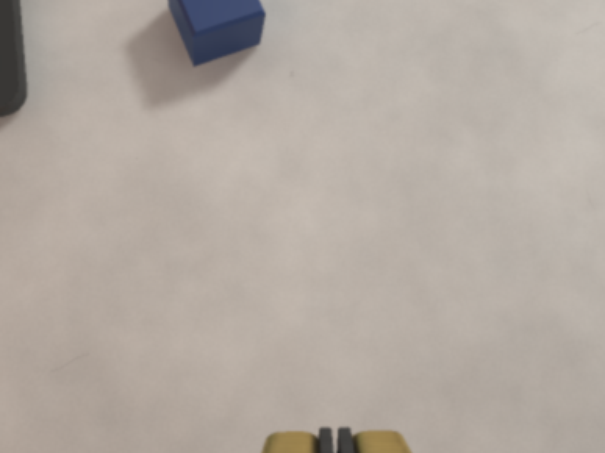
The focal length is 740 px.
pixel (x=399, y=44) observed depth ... 0.31 metres
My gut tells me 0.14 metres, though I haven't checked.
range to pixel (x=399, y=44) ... 0.31 metres
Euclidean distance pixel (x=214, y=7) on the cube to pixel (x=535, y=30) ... 0.14 metres
